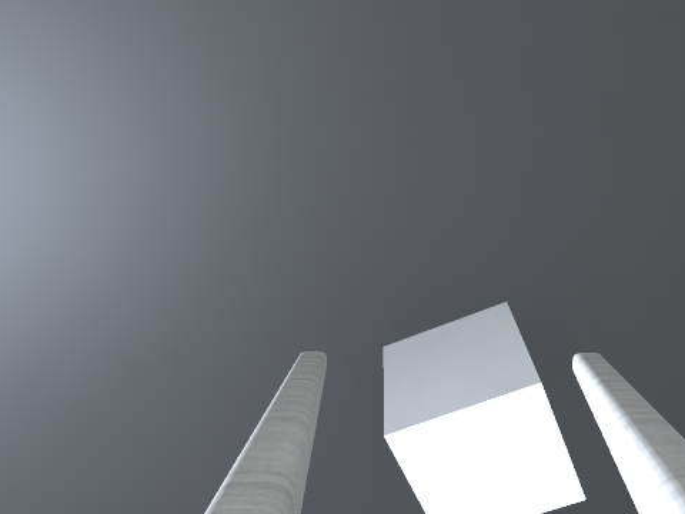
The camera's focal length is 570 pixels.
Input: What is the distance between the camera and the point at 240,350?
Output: 16.7 cm.
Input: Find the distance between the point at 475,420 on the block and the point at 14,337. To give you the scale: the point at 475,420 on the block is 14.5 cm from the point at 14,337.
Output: 14.5 cm.
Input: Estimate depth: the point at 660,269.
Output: 16.3 cm.
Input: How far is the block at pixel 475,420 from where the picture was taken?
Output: 13.8 cm.
